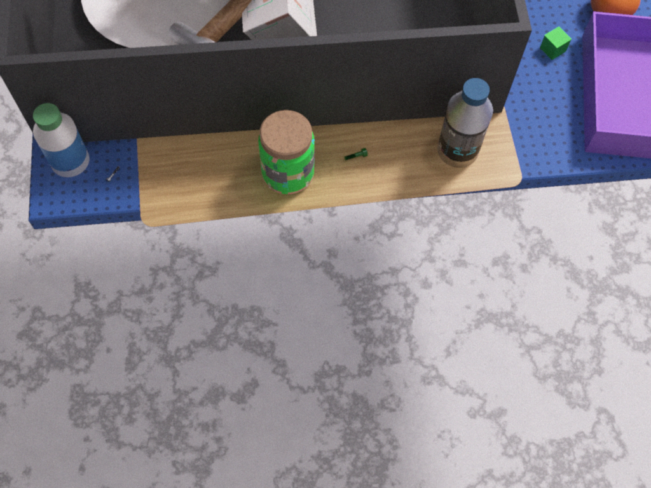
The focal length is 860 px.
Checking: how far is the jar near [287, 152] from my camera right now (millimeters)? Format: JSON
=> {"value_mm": 984}
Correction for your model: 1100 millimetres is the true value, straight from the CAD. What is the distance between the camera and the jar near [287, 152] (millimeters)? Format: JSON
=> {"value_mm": 1100}
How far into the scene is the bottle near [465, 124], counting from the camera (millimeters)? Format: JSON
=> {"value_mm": 1124}
